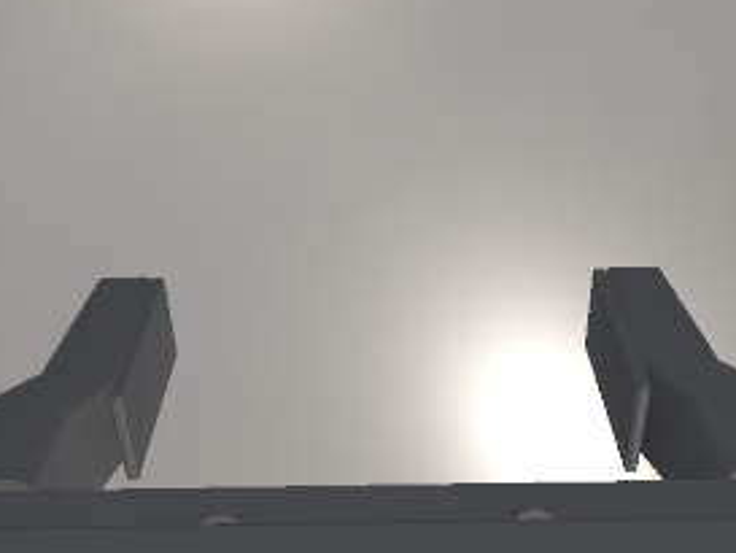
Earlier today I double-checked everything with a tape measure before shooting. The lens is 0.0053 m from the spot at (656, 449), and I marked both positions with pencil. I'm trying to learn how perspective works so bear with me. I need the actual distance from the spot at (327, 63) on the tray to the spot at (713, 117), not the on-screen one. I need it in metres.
0.09 m
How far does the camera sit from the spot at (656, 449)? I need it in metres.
About 0.12 m, going by the photo. Is 0.0053 m a typo?
